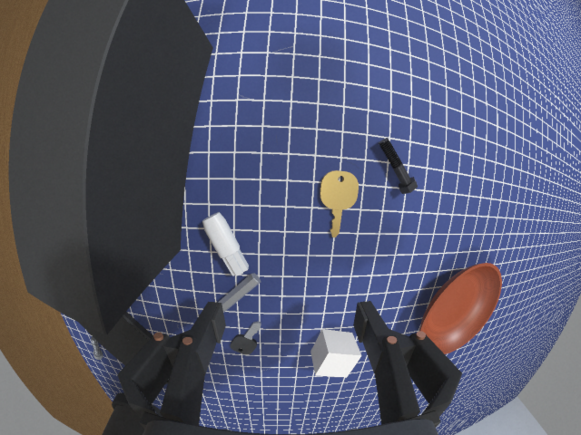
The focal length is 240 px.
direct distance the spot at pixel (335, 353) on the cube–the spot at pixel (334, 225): 10 cm
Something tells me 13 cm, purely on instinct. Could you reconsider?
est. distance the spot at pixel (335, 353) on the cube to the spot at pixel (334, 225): 10 cm
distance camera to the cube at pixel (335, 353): 15 cm
